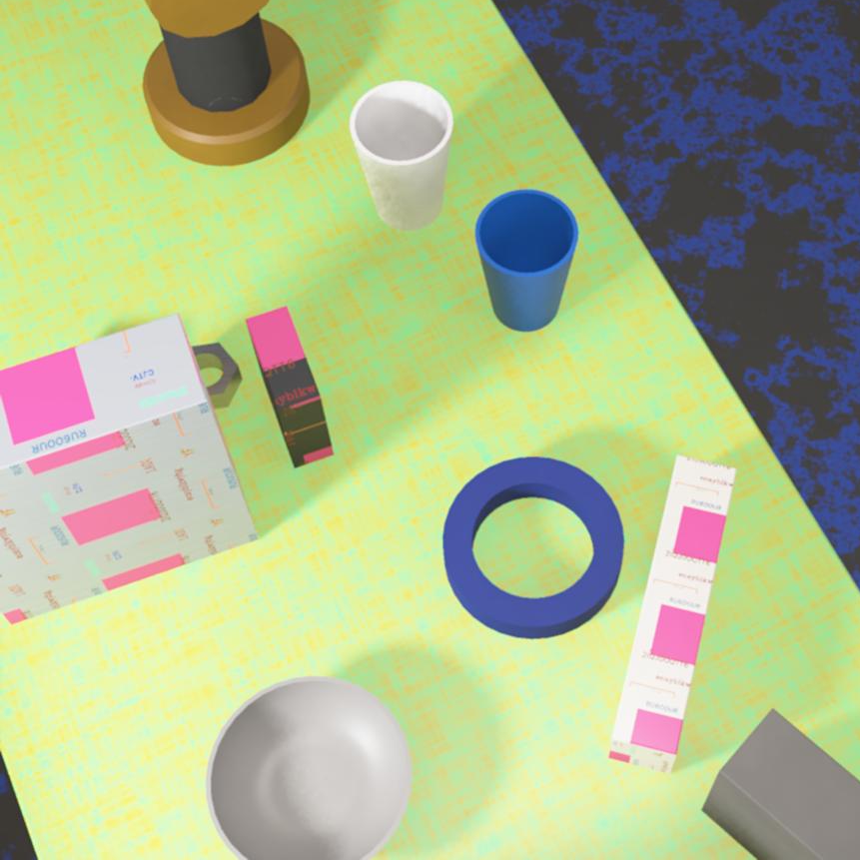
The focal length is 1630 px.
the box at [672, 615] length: 0.187 meters
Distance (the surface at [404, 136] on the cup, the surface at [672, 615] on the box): 0.385 meters
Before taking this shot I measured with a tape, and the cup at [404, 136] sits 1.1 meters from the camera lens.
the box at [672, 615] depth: 0.94 meters
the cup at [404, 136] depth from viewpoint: 1.1 meters
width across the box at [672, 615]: 0.036 meters
